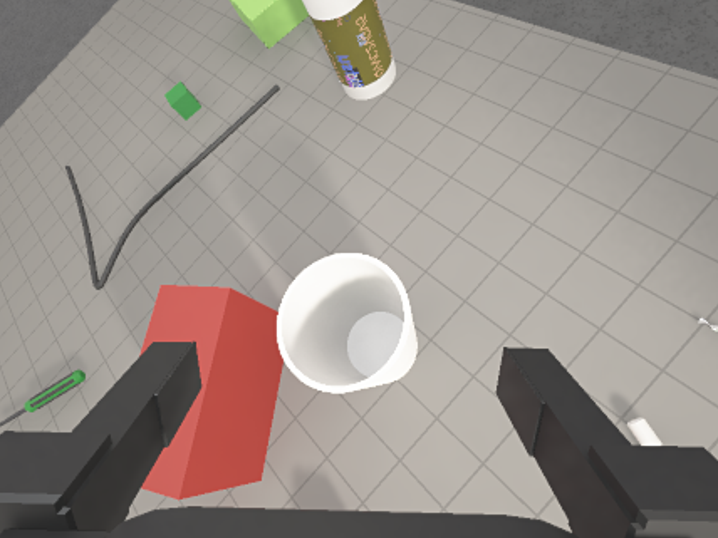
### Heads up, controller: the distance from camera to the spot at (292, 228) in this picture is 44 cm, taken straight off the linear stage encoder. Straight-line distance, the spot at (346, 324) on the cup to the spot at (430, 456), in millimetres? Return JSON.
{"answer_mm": 128}

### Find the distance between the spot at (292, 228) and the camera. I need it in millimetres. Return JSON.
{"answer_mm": 440}

